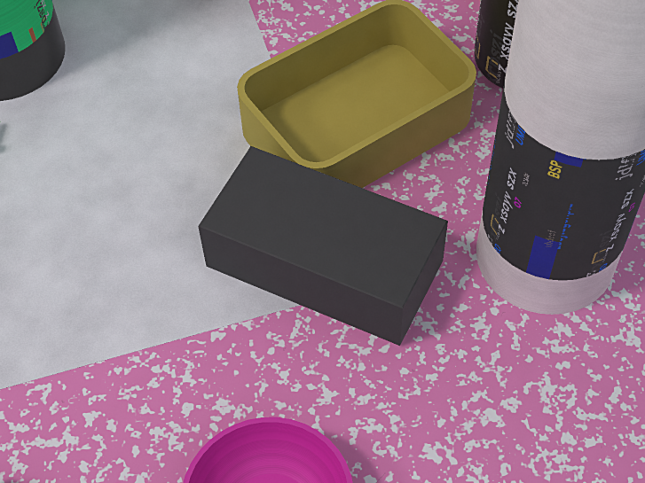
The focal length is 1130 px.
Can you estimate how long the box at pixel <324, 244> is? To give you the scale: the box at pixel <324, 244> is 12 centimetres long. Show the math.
Real span ≈ 12.0 cm (as stated)
There's nothing to calculate: the length is 12.0 cm.
